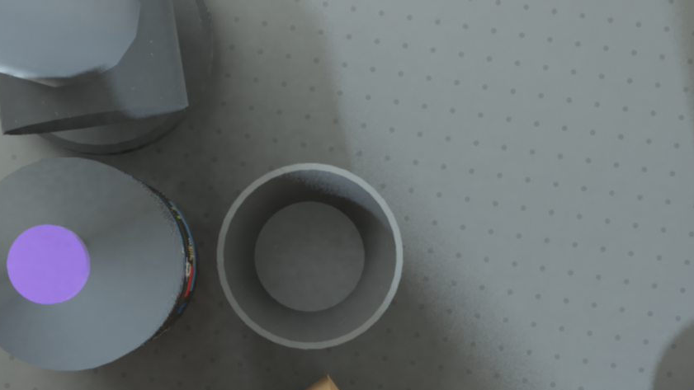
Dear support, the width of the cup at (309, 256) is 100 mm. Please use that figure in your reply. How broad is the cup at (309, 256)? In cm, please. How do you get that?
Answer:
Physical span ≈ 10.0 cm, as given
Answer: 10.0 cm
